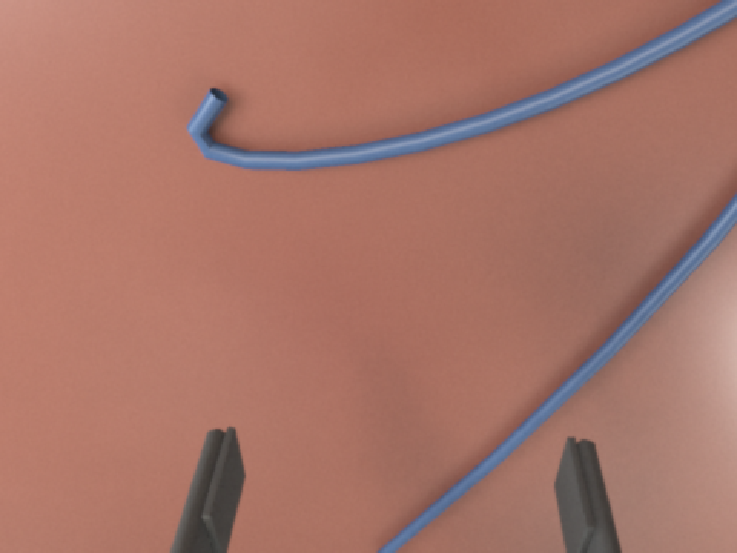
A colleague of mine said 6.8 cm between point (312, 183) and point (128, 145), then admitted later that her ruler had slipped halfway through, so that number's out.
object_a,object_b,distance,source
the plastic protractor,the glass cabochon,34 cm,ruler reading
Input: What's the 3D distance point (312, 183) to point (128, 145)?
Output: about 5.8 cm
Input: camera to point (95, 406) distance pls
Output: about 29 cm
